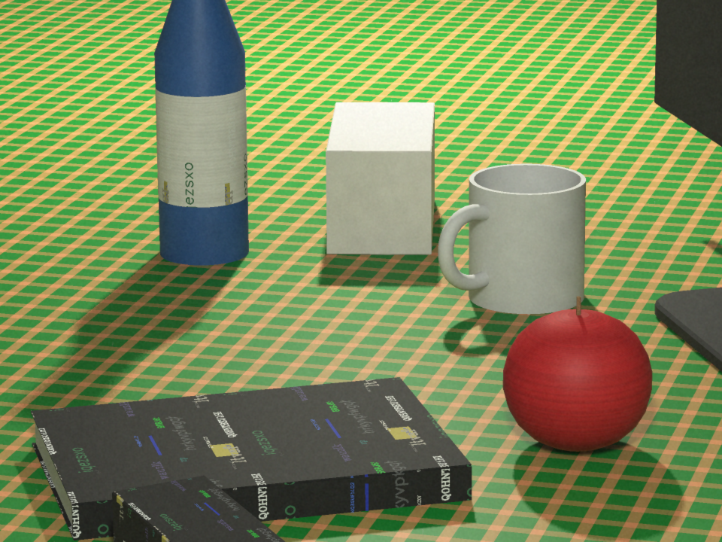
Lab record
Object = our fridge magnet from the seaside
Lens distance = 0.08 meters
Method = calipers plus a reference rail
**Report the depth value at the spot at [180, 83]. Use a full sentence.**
The scene depth at the spot at [180, 83] is 1.94 meters.

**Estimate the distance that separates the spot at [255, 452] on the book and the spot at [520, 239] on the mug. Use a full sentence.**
The straight-line distance between the spot at [255, 452] on the book and the spot at [520, 239] on the mug is 0.34 meters.

